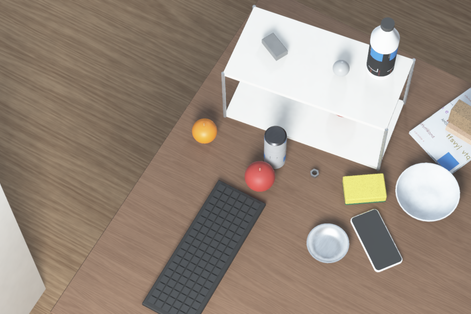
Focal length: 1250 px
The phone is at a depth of 9.7 ft.
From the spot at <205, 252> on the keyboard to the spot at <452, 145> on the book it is 2.2 ft.
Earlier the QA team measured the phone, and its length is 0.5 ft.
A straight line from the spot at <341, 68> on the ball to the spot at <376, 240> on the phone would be 1.4 ft long.
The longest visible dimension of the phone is 0.5 ft.
